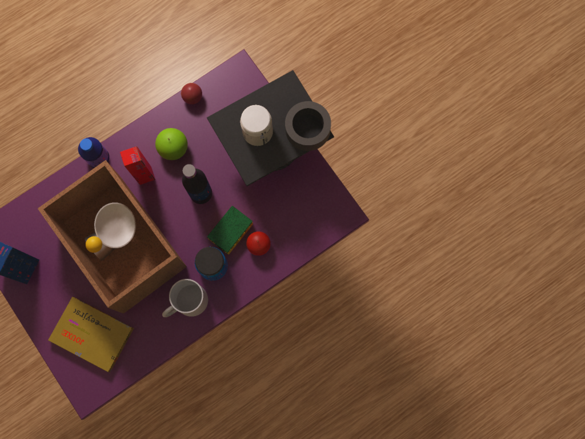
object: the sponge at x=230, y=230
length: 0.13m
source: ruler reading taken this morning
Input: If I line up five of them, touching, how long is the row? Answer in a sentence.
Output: It works out to 0.65m.
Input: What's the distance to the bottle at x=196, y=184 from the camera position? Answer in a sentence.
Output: The depth at the bottle at x=196, y=184 is 2.37m.
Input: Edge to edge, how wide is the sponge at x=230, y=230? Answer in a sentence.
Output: The width across the sponge at x=230, y=230 works out to 0.09m.
